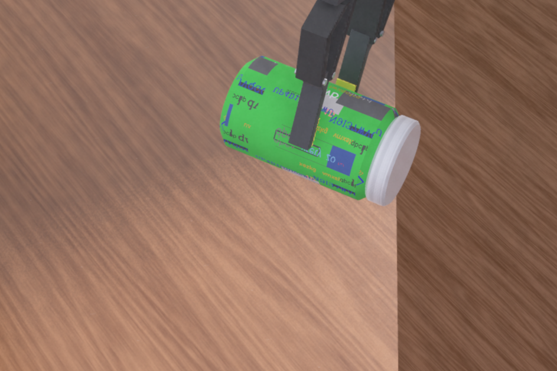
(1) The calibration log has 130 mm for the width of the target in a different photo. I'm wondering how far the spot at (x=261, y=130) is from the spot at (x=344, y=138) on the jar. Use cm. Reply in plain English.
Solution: Just about 5.9cm.
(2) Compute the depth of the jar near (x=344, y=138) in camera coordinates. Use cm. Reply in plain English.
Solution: It's roughly 112cm from the lens.
